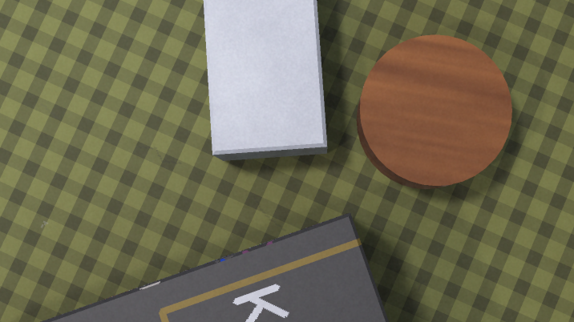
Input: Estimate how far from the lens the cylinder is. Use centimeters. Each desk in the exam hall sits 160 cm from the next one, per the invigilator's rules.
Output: 27
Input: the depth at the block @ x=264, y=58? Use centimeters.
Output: 27.1
